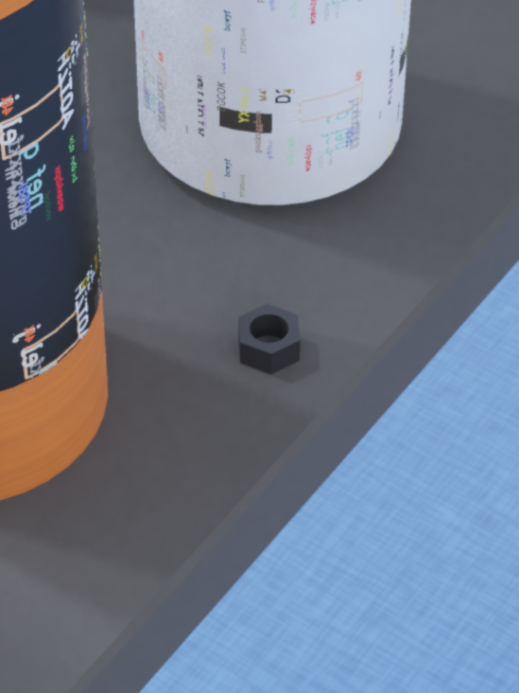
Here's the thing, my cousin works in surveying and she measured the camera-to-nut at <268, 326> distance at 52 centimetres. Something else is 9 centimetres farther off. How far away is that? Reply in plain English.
That comes to 61 centimetres.
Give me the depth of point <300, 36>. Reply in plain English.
That's 50.8 centimetres.
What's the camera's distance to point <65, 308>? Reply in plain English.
It's 46.2 centimetres away.
